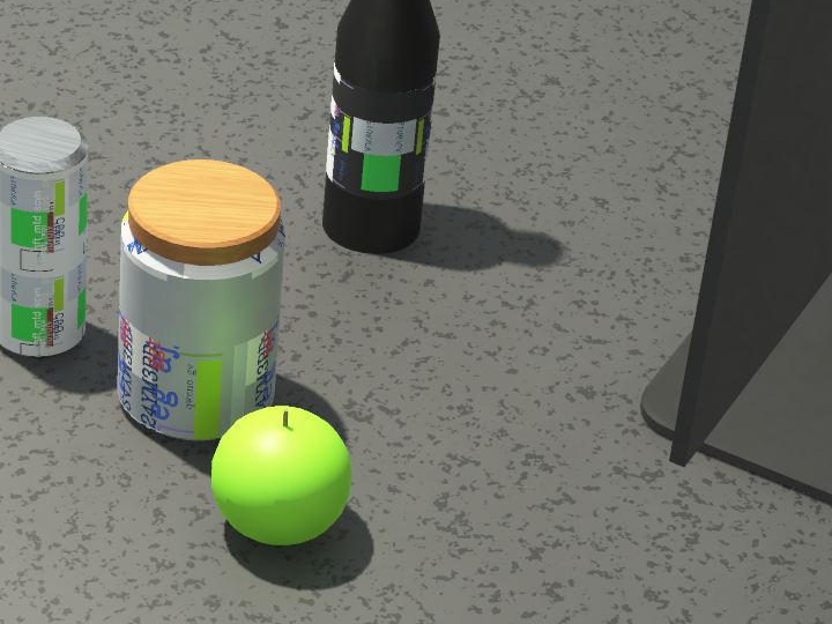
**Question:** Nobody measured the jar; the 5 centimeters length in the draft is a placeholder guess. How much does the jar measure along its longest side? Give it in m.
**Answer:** 0.15

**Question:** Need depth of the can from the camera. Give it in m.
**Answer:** 1.43

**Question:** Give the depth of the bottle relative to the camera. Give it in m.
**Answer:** 1.52

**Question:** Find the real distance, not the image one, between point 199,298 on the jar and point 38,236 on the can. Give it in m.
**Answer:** 0.11

